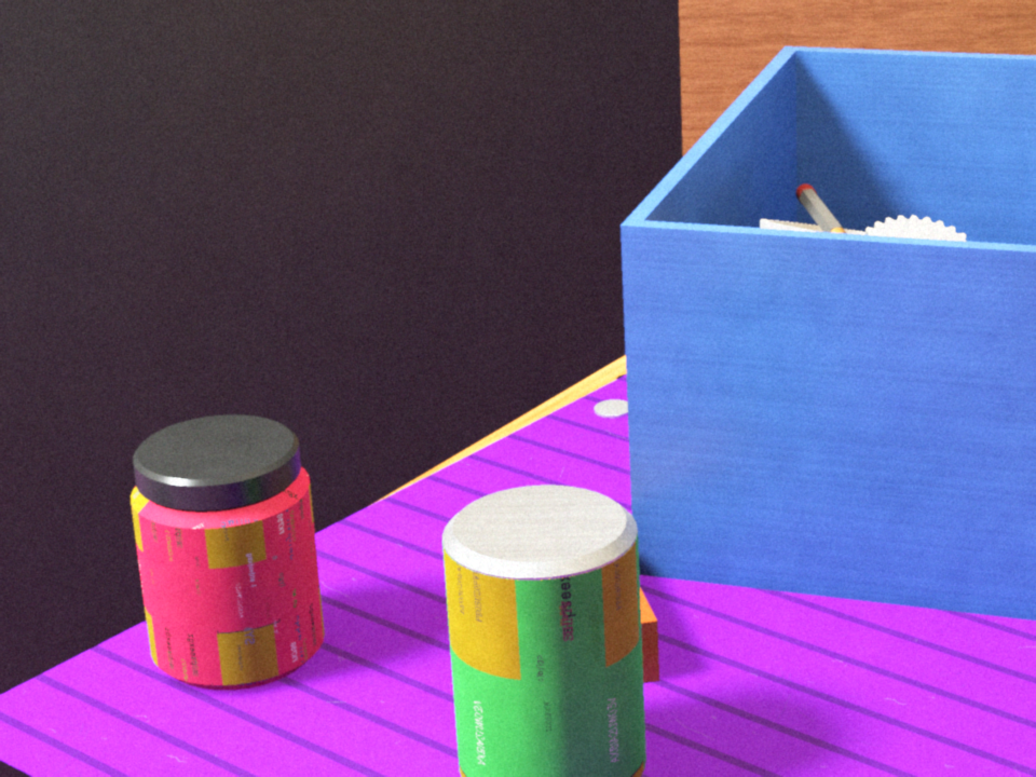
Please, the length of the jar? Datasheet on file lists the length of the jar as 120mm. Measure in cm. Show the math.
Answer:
Real span ≈ 12.0 cm, as given
Answer: 12.0 cm
